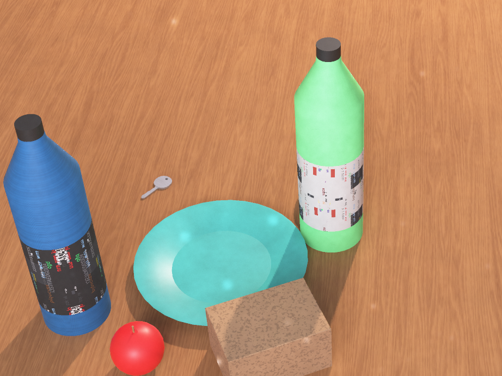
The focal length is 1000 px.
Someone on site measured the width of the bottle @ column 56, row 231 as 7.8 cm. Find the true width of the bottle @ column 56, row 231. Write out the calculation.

True span: about 7.8 cm (your figure)
Answer: 7.8 cm
